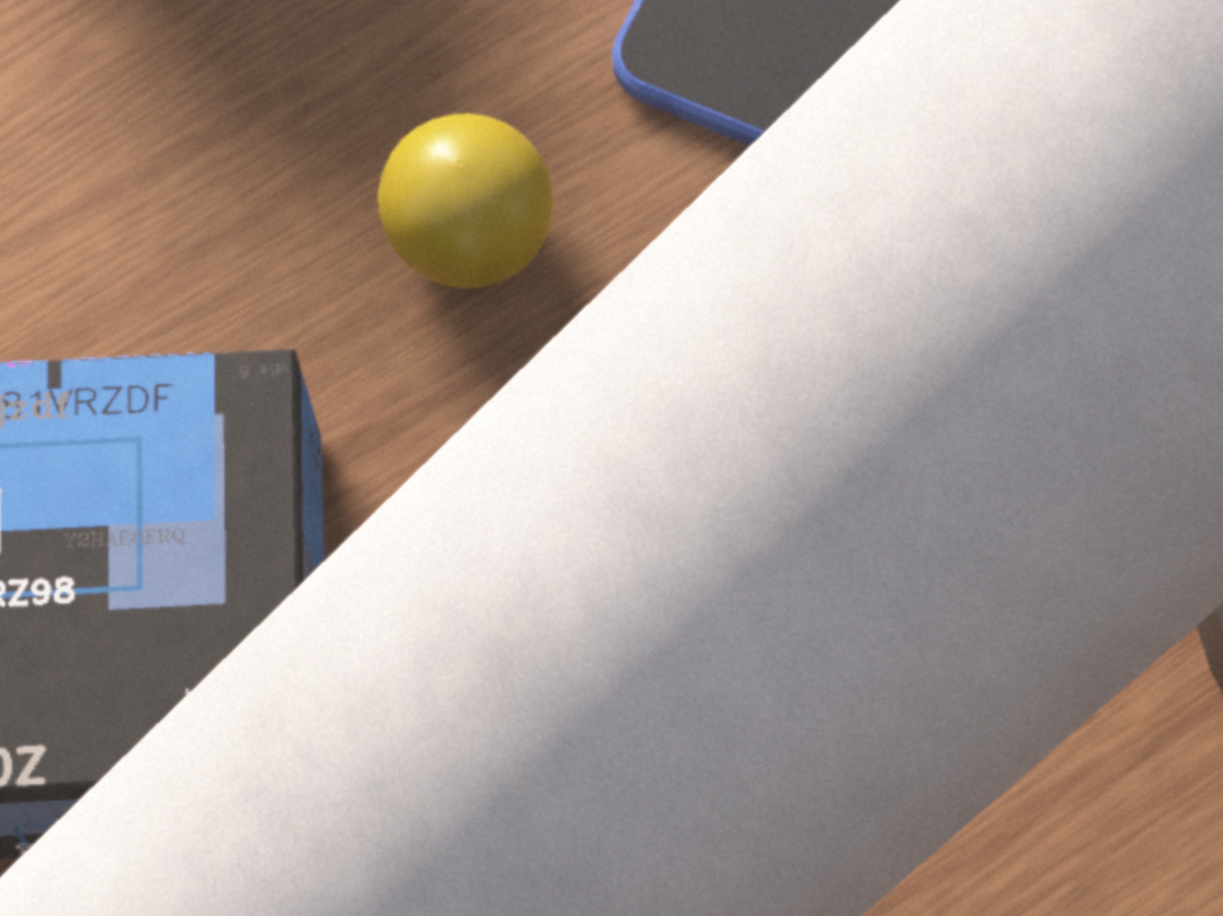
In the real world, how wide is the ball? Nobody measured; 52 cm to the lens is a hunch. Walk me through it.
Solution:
Distance from the camera ≈ 85.0 cm
Edges: (379, 210), (551, 191)
Apparent size = sqrt((551 - 379)^2 + (210 - 191)^2) = 173 px
Focal length ≈ 3750 px
Real size = distance from the camera * apparent size / focal length = 85.0 * 173 / 3750 = 3.9 cm
